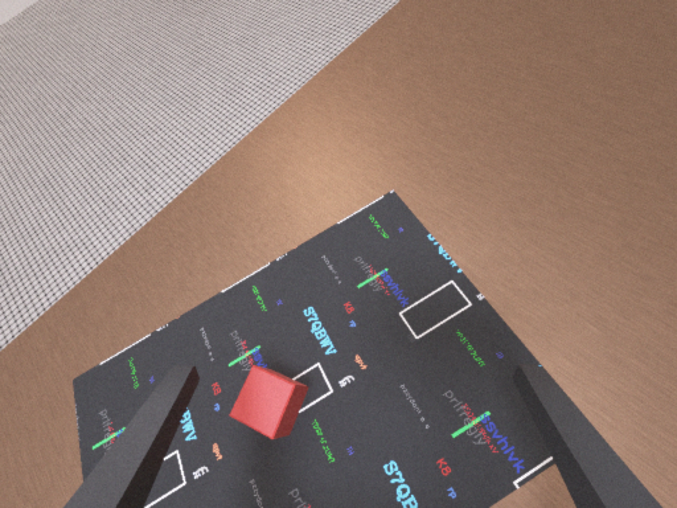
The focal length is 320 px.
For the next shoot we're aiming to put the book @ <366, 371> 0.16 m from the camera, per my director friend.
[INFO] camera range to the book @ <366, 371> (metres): 0.158
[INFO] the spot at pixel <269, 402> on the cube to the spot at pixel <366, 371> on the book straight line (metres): 0.049
